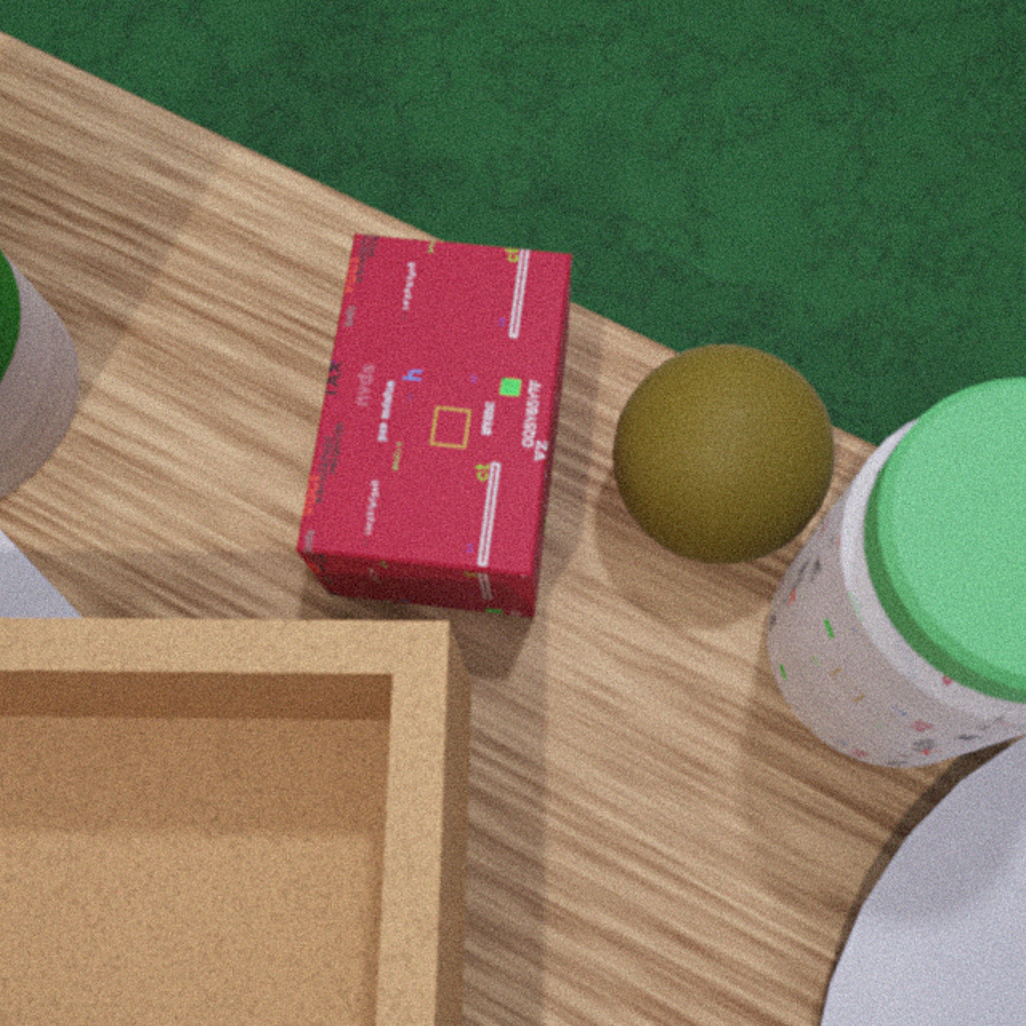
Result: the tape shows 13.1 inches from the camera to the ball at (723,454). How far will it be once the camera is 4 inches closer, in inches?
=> 9.1 inches
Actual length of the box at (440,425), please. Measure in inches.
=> about 4.4 inches
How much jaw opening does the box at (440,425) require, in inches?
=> about 2.7 inches
